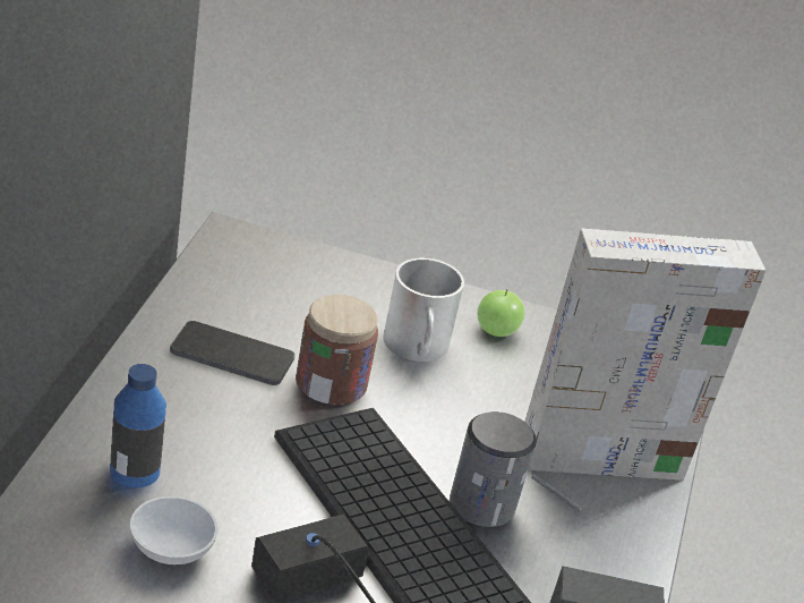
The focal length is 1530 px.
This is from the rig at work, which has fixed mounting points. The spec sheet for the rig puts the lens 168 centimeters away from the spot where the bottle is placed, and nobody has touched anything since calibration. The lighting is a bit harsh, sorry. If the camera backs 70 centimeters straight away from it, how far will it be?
That comes to 238 centimeters.

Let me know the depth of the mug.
It's 192 centimeters away.

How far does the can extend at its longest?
It's 13 centimeters long.

